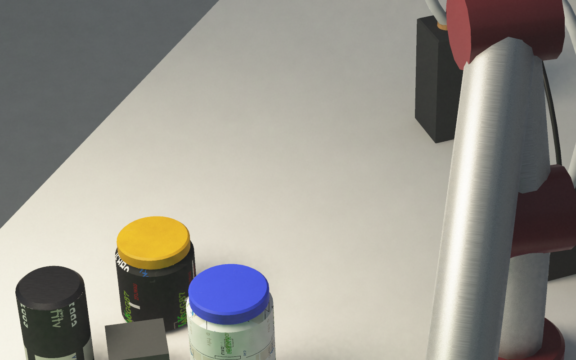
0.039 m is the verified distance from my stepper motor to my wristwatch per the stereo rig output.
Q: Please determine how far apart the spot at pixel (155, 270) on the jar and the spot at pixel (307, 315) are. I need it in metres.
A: 0.17 m
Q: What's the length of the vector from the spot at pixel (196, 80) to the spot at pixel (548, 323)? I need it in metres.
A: 0.66 m
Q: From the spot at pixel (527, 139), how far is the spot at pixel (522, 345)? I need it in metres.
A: 0.22 m
